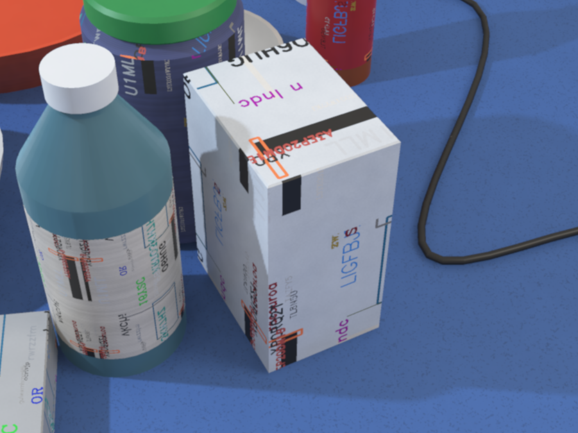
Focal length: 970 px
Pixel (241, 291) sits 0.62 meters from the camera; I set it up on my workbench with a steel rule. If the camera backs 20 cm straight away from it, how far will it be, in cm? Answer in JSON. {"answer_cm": 82}
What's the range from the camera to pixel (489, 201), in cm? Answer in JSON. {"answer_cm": 74.1}
